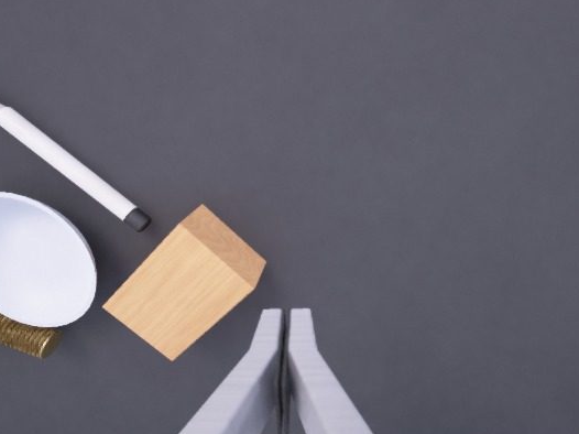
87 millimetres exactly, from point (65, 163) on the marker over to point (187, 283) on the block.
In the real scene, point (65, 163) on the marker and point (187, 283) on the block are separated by 87 millimetres, point to point.
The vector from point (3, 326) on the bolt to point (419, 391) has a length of 253 millimetres.
